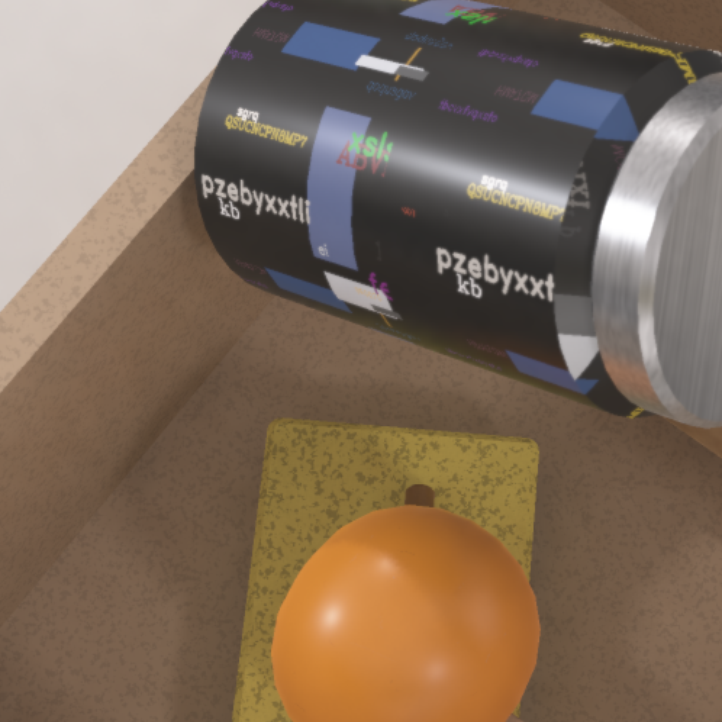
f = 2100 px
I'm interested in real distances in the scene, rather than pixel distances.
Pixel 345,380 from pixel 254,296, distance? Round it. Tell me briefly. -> About 3 centimeters.
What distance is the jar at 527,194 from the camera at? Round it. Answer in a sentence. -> I'd estimate 40 centimeters.
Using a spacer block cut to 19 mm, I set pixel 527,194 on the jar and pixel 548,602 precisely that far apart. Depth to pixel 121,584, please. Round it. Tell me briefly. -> Close to 57 centimeters.
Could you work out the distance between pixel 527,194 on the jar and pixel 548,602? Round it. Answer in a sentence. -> Roughly 19 centimeters. The 19 mm figure must have the wrong number or unit.
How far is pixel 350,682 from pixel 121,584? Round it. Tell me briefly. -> About 13 centimeters, straight-line.
